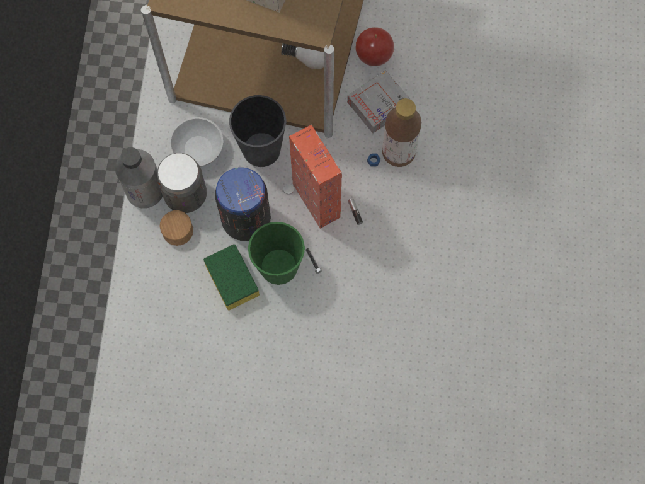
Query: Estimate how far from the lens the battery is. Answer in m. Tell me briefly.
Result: 1.78 meters, roughly.
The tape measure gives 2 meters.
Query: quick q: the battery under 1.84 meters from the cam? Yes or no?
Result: no
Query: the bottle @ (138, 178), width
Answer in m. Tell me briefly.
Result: 0.07 meters wide.
